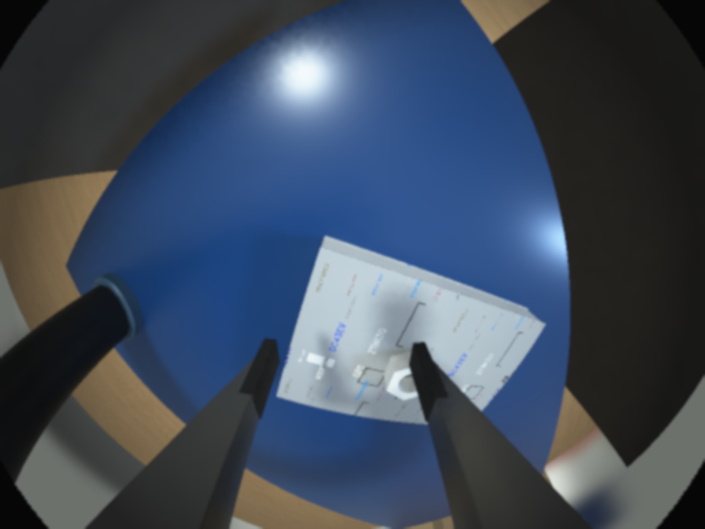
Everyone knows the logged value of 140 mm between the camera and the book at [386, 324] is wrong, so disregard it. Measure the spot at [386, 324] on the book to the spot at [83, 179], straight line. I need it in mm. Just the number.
1782
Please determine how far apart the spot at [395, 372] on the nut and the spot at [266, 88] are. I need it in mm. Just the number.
253
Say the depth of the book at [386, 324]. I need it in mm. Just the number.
192
